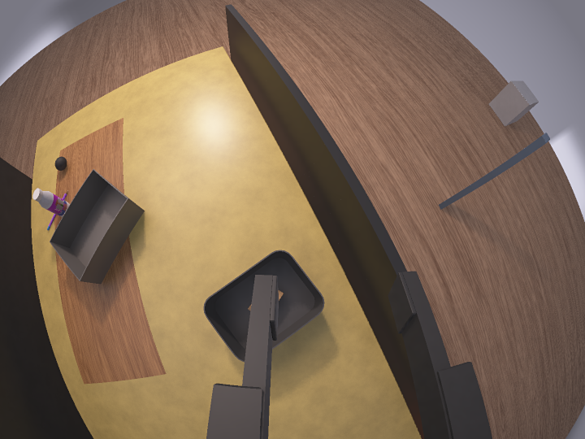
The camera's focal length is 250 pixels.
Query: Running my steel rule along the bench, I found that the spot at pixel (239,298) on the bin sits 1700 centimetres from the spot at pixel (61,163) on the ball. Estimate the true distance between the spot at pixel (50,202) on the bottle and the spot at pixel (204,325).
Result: 49.8 centimetres.
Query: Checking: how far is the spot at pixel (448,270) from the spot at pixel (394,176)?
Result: 71.1 centimetres.
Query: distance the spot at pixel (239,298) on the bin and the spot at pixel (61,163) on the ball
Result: Roughly 65.2 centimetres. The 1700 centimetres figure must have the wrong number or unit.
